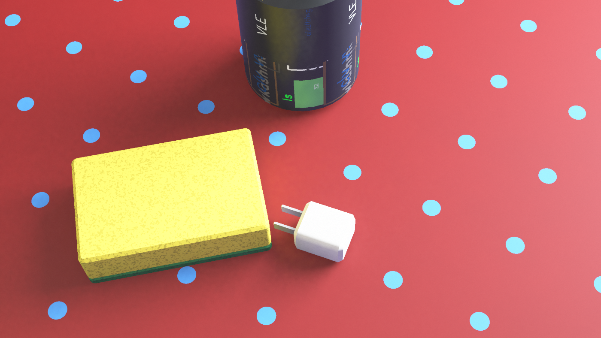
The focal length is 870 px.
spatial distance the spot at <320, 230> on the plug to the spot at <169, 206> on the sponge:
9 cm
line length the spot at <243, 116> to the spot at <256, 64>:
4 cm
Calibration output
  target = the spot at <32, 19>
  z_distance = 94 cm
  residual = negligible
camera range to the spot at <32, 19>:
94 cm
